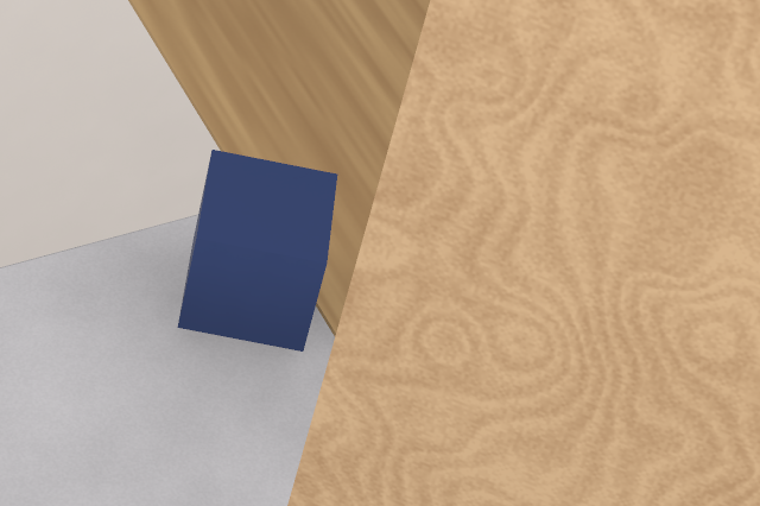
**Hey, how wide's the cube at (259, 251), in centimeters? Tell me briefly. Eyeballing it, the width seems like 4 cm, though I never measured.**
Around 3 centimetres across.

